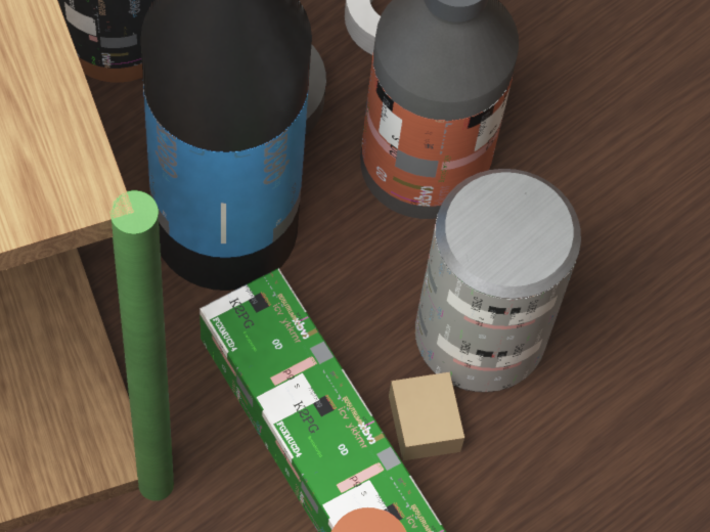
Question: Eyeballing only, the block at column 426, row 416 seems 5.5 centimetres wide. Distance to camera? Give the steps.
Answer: Actual size ≈ 3.1 cm
Edge pixels: (395, 422), (457, 409)
Size in the image = √((457 − 395)² + (422 − 409)²) = 63 px
Focal length ≈ 2150 px
Depth = focal length × actual size / size in the image = 2150 × 3.1 / 63 = 105.8 cm
